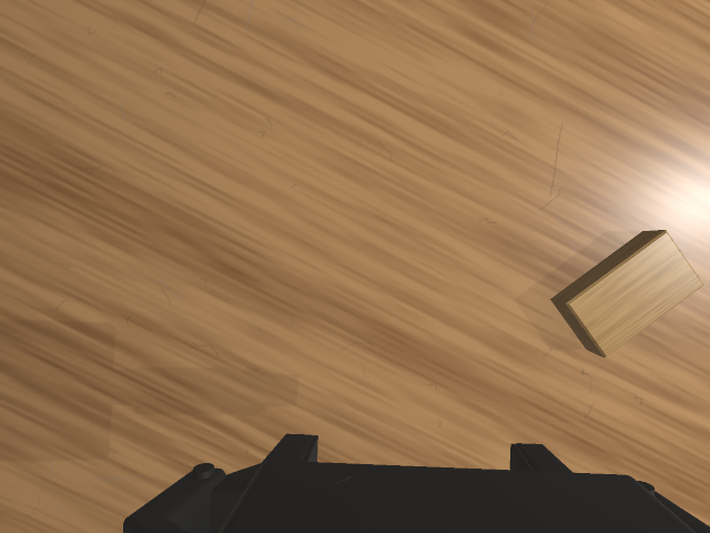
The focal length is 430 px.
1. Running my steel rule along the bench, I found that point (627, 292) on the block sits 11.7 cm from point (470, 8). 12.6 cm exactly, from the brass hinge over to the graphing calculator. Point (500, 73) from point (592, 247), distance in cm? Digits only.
7.4
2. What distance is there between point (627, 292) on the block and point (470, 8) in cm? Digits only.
11.7
